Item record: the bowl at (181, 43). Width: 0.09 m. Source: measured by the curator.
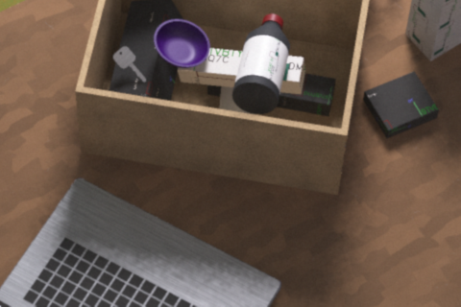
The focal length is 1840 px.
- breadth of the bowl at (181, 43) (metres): 0.09
